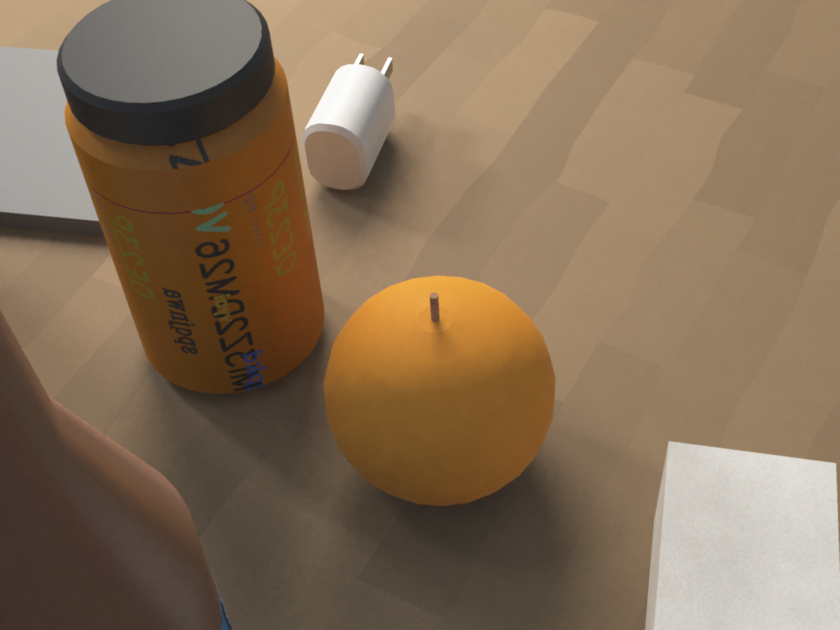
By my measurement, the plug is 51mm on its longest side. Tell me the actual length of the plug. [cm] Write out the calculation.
True size = 5.1 cm, as given
So the length is 5.1 cm.
